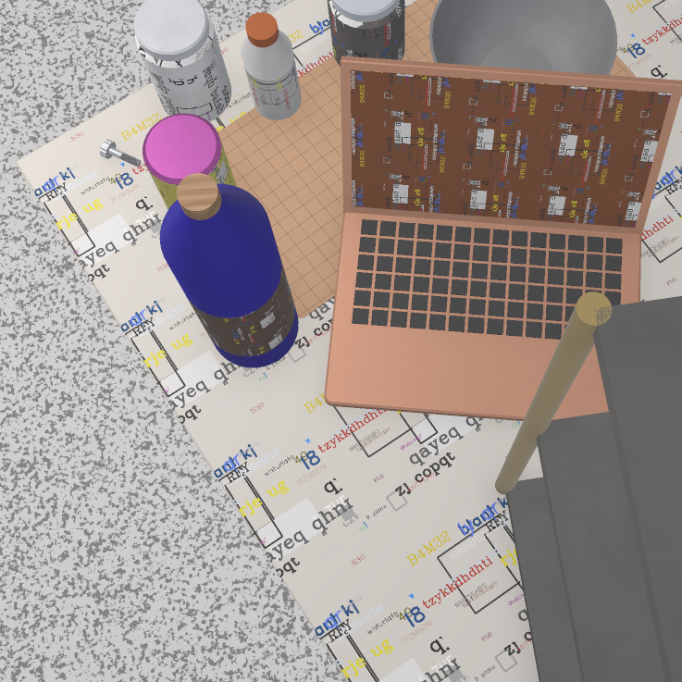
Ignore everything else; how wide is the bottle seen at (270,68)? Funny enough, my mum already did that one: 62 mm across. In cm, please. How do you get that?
Physical size ≈ 6.2 cm (your figure)
No estimate is needed, so the answer is 6.2 cm.
